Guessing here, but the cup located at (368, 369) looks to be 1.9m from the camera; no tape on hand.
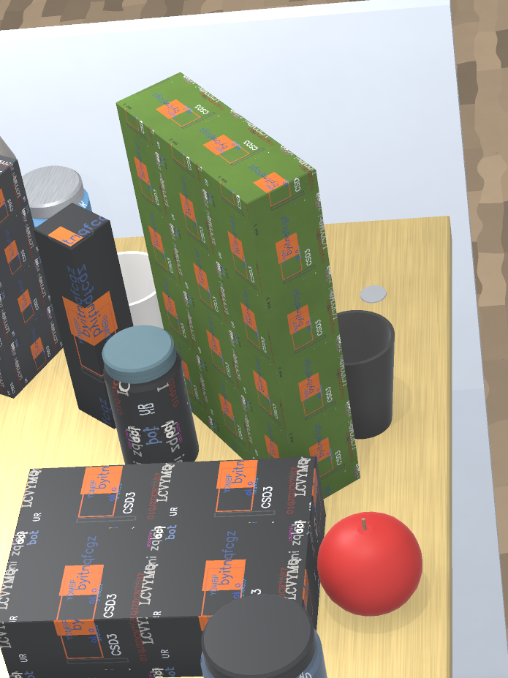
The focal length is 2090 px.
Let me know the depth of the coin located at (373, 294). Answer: 1.79m.
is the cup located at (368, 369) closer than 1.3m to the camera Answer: No.
